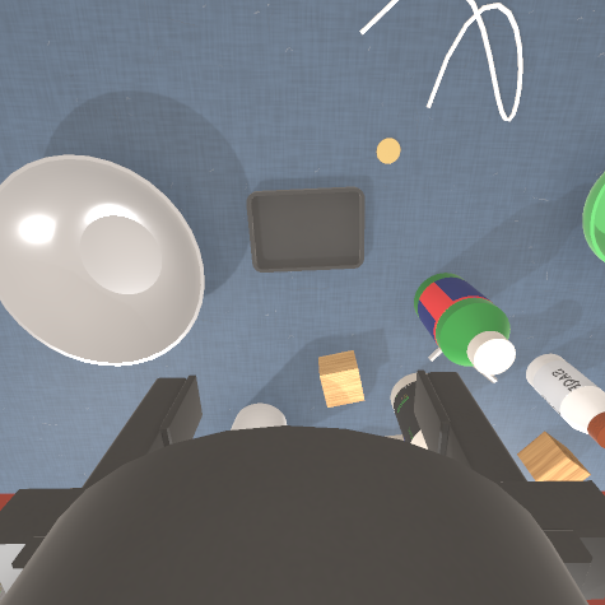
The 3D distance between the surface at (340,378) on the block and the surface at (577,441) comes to 30.9 cm.
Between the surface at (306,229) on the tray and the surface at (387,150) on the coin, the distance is 9.6 cm.
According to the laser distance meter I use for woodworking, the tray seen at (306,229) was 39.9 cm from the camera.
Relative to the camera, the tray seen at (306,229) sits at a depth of 39.9 cm.
